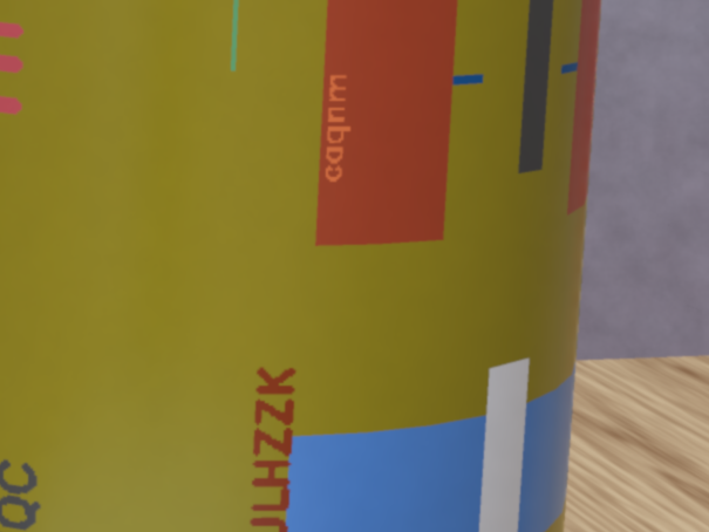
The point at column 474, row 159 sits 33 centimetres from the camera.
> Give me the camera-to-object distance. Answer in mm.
330 mm
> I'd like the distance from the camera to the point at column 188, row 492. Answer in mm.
324 mm
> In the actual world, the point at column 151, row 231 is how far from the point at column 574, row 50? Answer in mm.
71 mm
